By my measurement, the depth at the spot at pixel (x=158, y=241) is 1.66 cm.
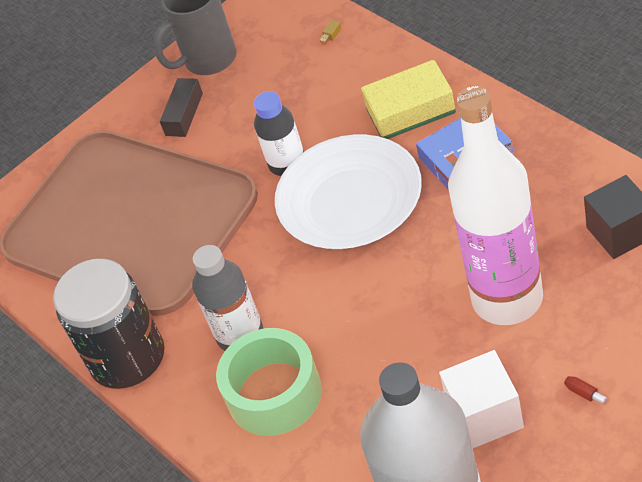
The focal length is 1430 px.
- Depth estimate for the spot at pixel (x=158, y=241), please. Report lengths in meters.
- 1.66 cm can't be right. It looks like about 1.66 meters.
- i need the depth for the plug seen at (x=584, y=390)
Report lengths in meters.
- 1.41 meters
